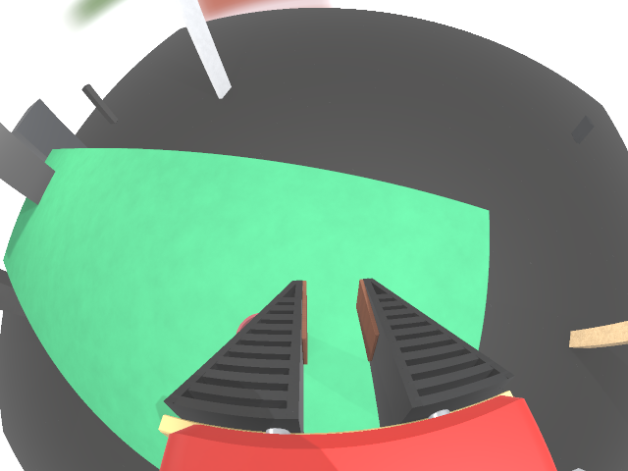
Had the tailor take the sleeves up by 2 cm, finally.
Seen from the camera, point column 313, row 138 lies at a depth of 163.9 cm.
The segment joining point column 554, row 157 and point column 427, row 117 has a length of 138.9 cm.
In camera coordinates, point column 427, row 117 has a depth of 165 cm.
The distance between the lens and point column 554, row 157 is 143 cm.
